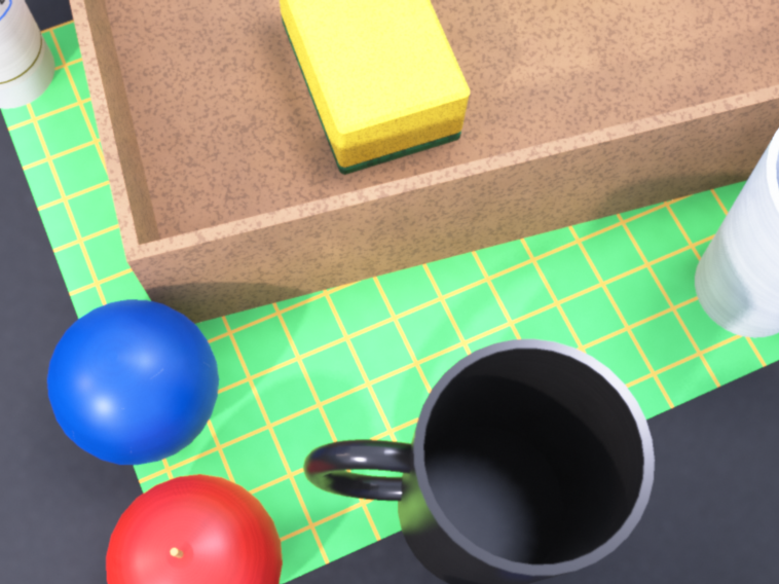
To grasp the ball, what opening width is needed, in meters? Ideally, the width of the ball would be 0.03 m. 0.064 m
